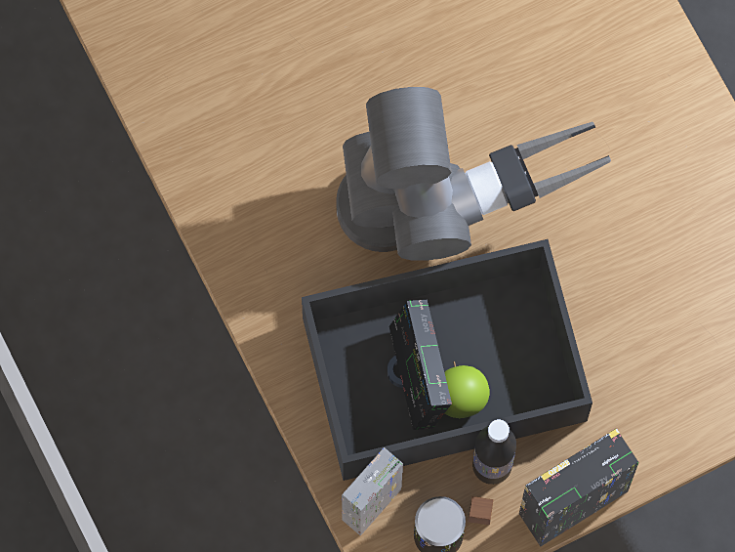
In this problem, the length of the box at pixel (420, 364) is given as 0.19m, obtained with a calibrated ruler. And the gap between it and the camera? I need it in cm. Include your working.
Physical span = 19.0 cm (your figure)
Edge pixels: (405, 303), (434, 425)
Span in pixels = √((434 - 405)² + (425 - 303)²) = 125 px
Focal length ≈ 3350 px
Depth = focal length × physical span / span in pixels = 3350 × 19.0 / 125 = 509.2 cm
